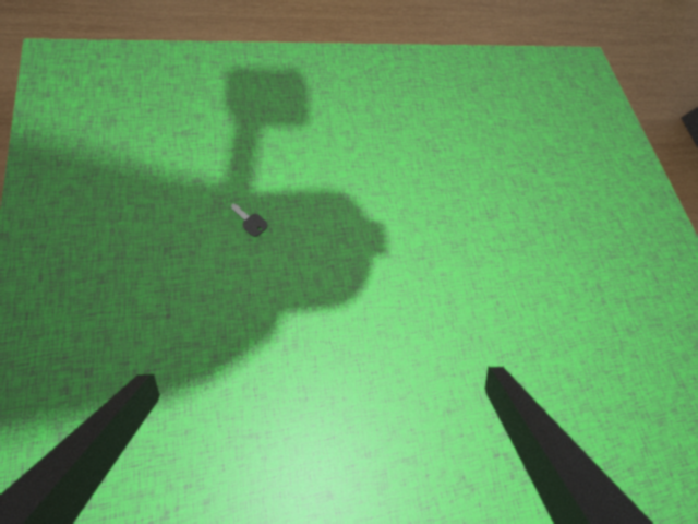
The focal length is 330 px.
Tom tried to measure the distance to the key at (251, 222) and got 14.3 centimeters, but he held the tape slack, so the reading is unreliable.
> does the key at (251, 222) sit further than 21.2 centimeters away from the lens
yes
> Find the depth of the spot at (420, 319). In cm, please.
30.2 centimeters
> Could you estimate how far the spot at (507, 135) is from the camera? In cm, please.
38.9 centimeters
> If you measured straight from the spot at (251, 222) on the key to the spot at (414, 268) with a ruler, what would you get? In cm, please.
16.1 centimeters
